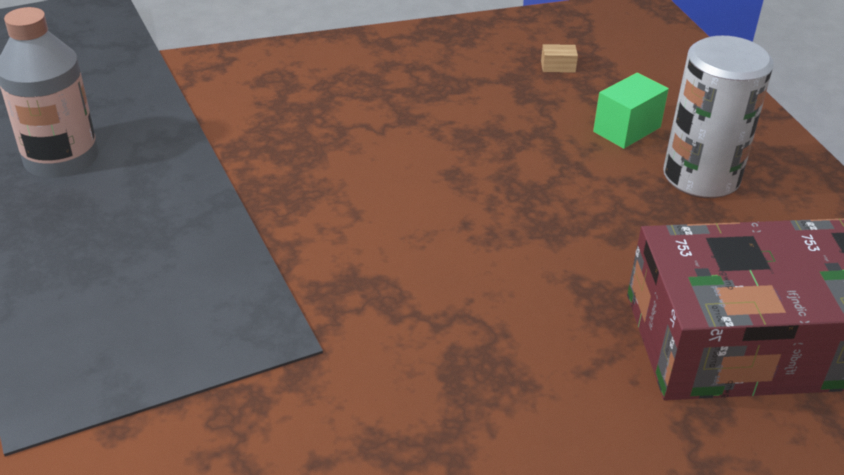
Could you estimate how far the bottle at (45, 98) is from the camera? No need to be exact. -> 80 centimeters
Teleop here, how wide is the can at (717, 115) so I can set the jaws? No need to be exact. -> 6 centimeters
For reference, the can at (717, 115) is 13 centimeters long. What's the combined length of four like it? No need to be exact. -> 52 centimeters
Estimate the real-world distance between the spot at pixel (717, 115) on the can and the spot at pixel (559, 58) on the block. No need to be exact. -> 23 centimeters
